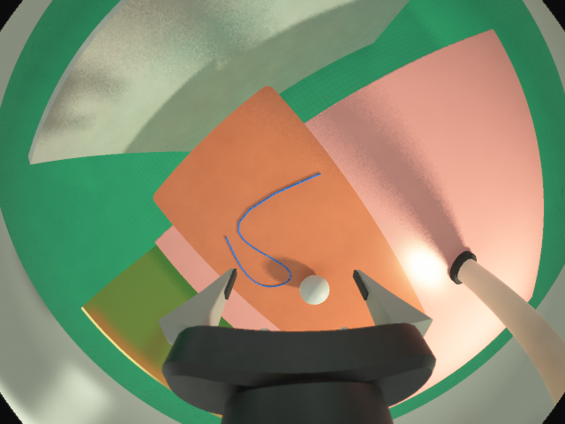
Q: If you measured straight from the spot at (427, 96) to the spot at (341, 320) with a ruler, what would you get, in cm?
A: 51.5
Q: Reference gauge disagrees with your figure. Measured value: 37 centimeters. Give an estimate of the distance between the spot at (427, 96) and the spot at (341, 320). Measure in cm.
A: 37
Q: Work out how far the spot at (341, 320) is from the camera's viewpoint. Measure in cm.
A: 30.6
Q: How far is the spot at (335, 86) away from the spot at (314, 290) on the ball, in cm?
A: 69.9
